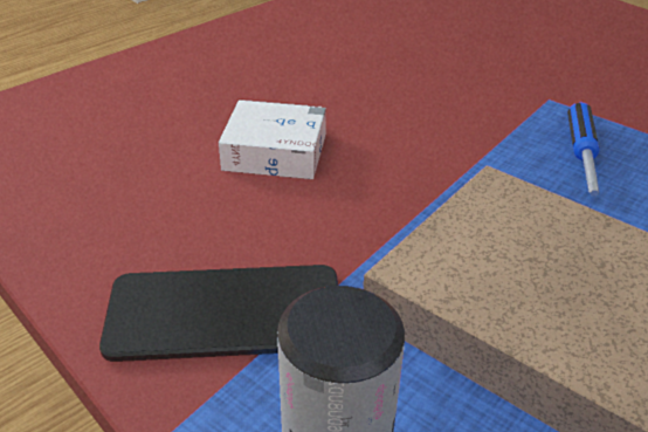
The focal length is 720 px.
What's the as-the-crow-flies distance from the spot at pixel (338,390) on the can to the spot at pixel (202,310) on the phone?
8.2 in.

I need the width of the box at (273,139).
3.3 in.

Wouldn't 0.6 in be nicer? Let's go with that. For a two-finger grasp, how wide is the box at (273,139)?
3.3 in.

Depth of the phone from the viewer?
18.6 in.

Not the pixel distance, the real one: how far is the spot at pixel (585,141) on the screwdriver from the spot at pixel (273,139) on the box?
10.5 in.

